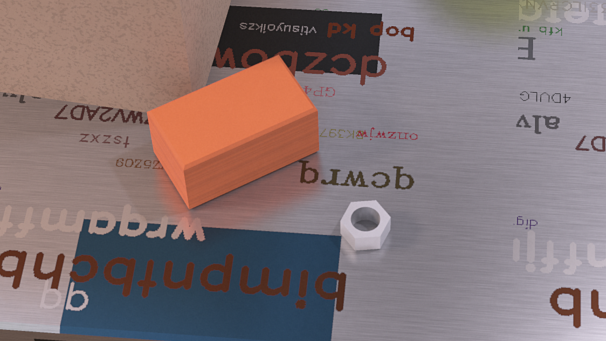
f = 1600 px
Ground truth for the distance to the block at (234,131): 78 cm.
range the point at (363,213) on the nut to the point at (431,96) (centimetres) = 8.5
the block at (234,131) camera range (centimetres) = 78
